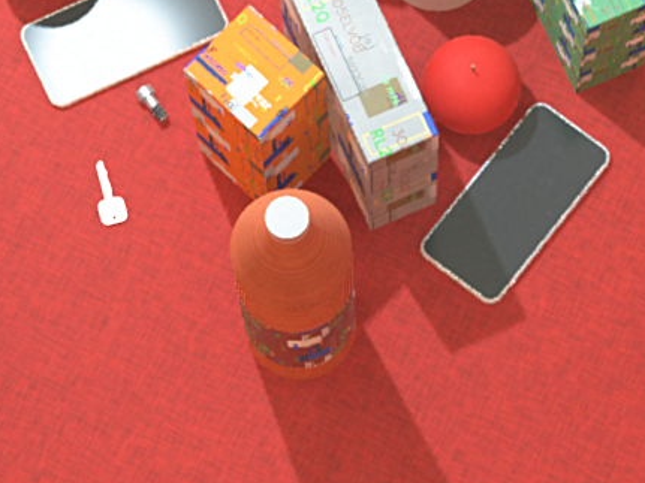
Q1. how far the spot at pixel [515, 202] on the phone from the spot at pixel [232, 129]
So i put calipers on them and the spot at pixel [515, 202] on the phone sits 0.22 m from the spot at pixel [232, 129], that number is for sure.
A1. 0.22 m.

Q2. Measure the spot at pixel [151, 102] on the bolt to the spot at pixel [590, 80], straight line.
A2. 0.29 m.

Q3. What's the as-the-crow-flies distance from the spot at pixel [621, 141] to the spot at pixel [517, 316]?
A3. 0.14 m.

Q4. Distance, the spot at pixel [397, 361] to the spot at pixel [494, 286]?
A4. 0.08 m.

